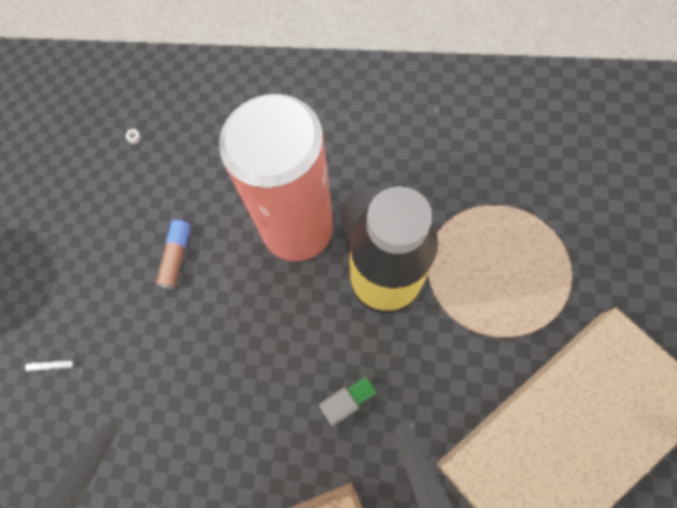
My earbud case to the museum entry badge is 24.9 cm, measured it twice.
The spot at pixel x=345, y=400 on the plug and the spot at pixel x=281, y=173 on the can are 16 cm apart.
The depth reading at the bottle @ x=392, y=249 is 25 cm.
